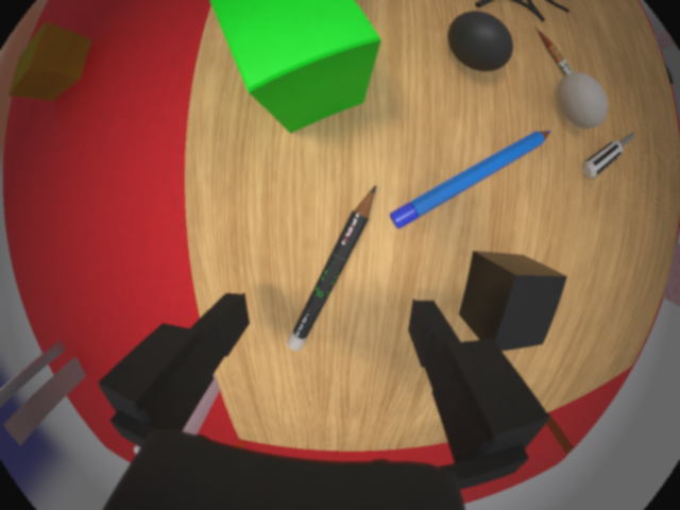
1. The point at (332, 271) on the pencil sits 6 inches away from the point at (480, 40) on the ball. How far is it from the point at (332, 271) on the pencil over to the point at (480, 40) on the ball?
6 inches
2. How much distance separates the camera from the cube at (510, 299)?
4 inches.
